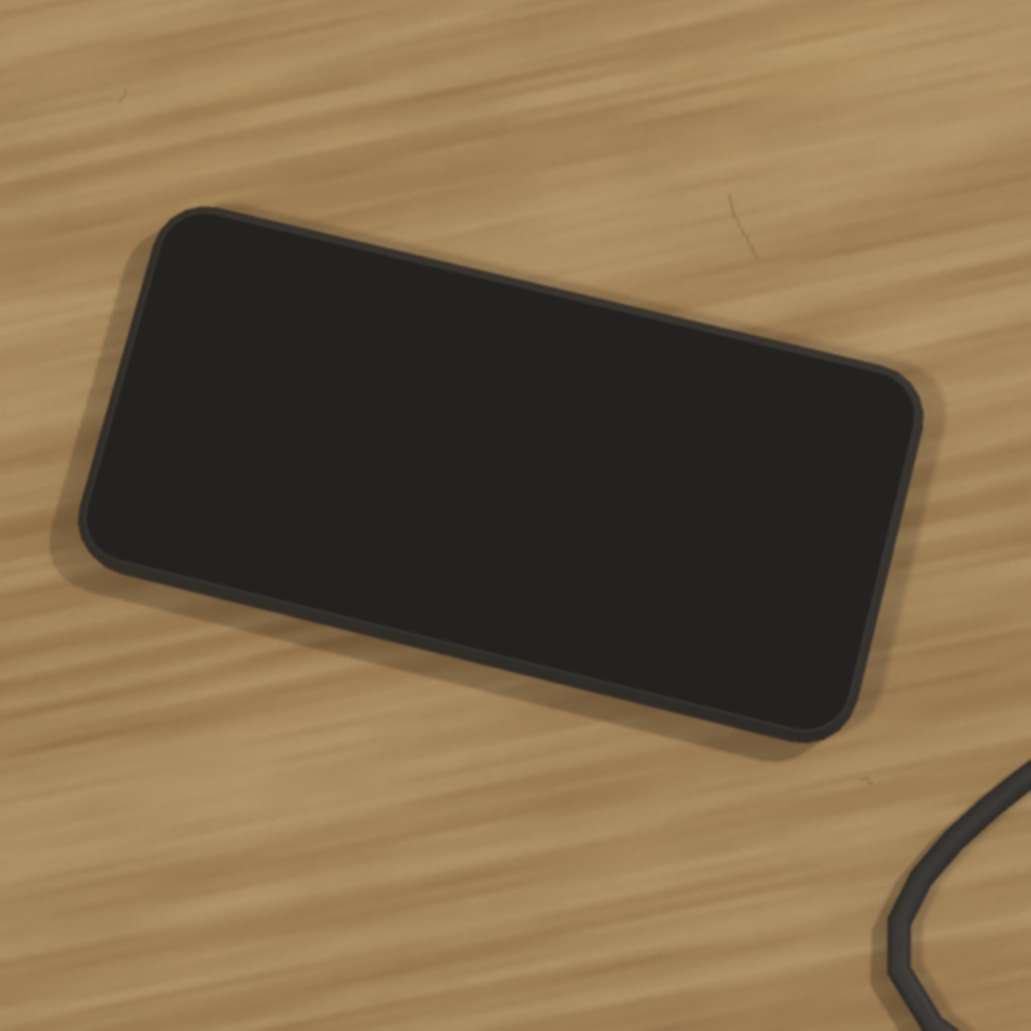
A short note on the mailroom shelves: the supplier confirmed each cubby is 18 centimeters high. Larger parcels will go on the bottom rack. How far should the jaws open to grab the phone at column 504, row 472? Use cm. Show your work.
Distance from the camera ≈ 66.5 cm
Edges: (455, 656), (547, 286)
Size in the image = √((547 − 455)² + (656 − 286)²) = 381 px
Focal length ≈ 3400 px
Physical size = distance from the camera × size in the image ÷ focal length = 66.5 × 381 ÷ 3400 = 7.5 cm
